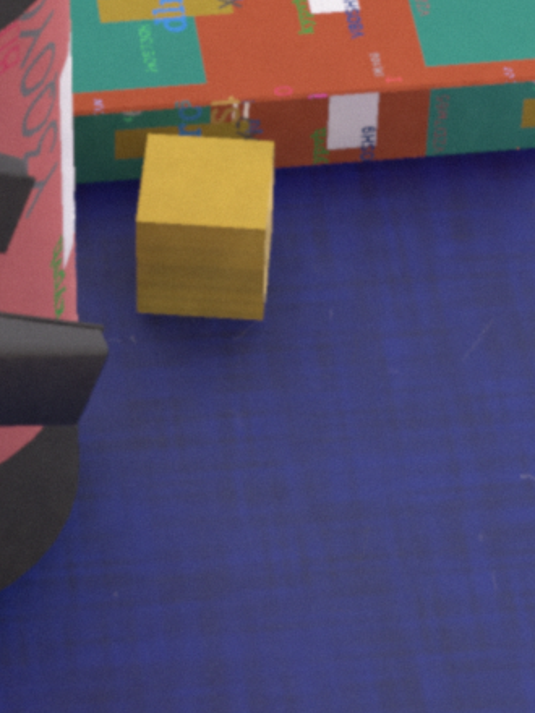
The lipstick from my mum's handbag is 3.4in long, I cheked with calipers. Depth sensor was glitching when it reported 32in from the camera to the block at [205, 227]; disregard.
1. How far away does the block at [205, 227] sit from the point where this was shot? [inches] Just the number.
31.2
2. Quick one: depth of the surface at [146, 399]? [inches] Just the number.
31.3
